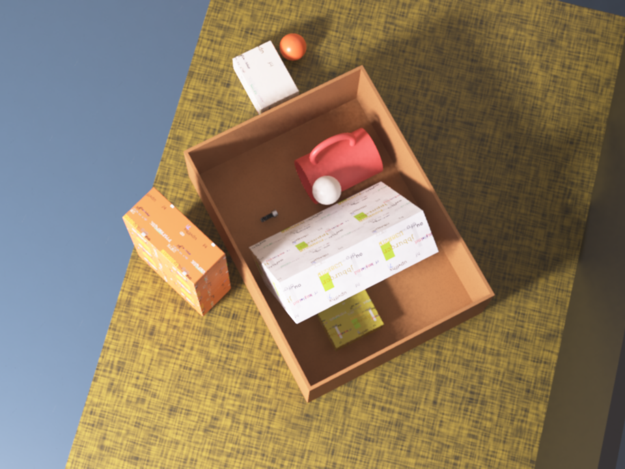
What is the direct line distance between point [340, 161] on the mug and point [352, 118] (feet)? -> 0.4 ft
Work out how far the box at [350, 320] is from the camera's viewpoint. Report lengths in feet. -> 6.2 ft
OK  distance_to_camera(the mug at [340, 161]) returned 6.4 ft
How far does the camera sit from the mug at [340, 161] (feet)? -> 6.4 ft
